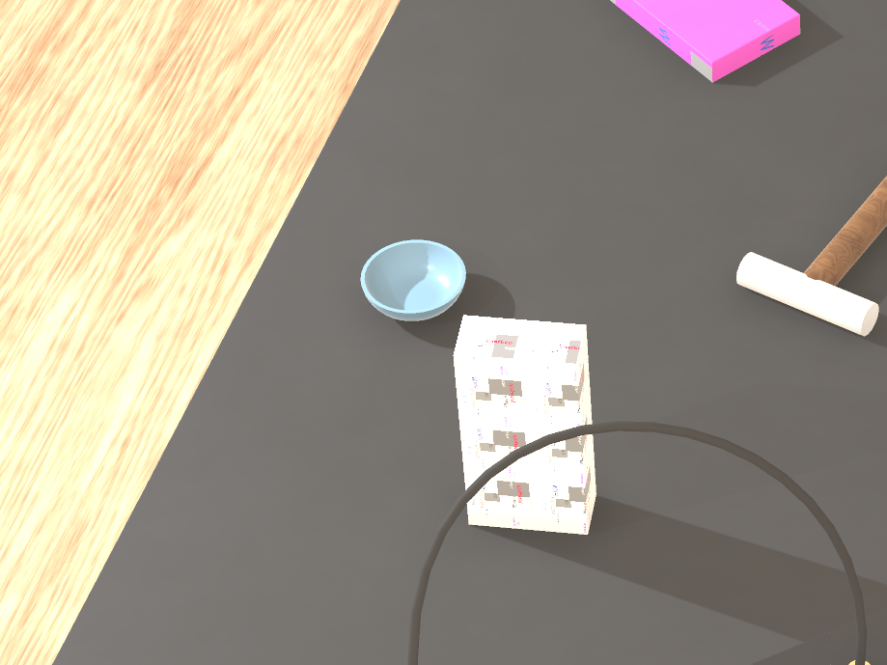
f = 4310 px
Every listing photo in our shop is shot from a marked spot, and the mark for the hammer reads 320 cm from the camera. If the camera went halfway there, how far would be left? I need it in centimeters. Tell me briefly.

Going by the figure you gave, it's 160 centimetres.

